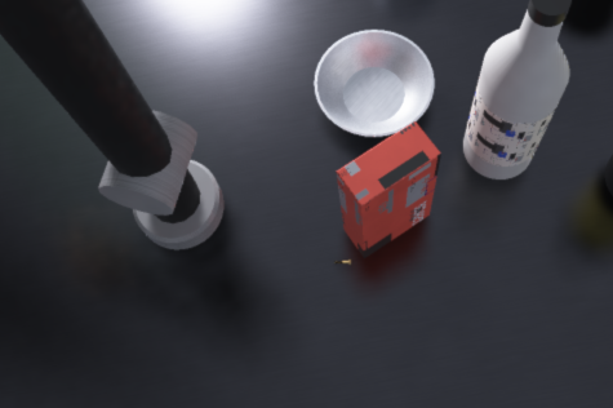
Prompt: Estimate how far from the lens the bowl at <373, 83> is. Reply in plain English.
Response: 925 mm, roughly.

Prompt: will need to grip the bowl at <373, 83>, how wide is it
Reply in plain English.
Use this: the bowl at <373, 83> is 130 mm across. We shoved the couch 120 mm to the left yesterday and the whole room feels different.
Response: The answer is 130 mm.

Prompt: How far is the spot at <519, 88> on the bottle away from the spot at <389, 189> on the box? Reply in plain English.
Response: 140 mm

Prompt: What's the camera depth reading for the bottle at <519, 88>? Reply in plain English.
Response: The depth is 679 mm.

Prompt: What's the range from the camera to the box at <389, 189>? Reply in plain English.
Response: That's 680 mm.

